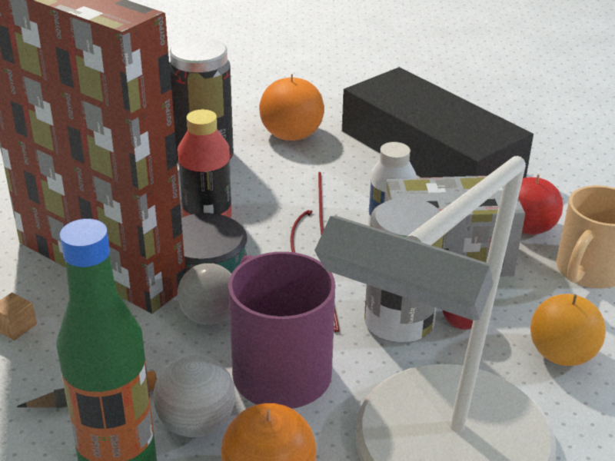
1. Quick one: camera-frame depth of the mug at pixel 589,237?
912 mm
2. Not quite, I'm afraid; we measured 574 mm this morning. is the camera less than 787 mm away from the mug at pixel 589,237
Yes
